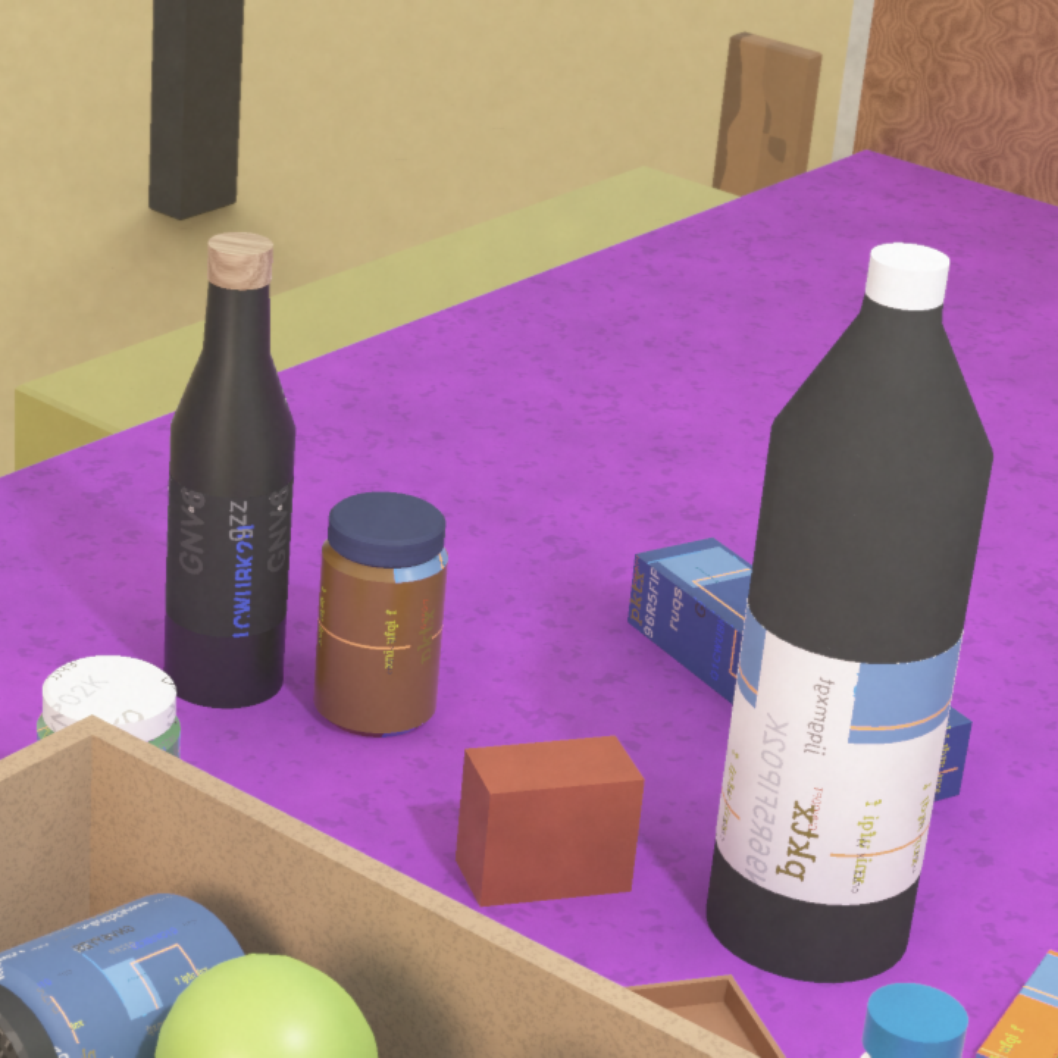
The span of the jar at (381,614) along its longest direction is 0.118 m.
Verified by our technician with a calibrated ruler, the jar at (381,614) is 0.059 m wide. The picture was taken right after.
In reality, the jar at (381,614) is 0.059 m wide.
